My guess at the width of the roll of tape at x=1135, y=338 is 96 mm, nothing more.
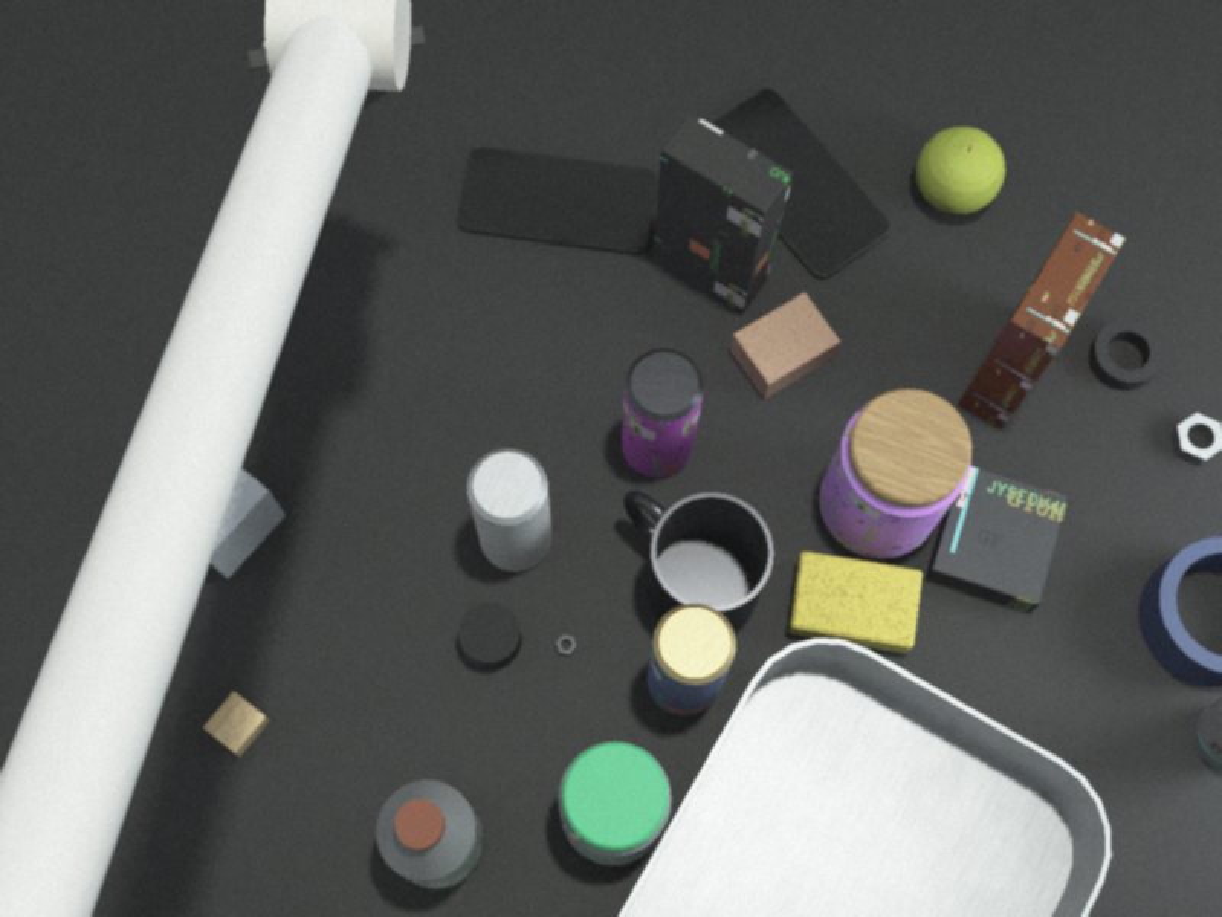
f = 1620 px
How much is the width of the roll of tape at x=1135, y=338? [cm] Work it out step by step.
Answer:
Depth ≈ 123.2 cm
Edges: (1099, 380), (1151, 328)
Size in pixels = √((1151 - 1099)² + (380 - 328)²) = 74 px
Actual size = depth × size in pixels / focal length = 123.2 × 74 / 1620 = 5.6 cm
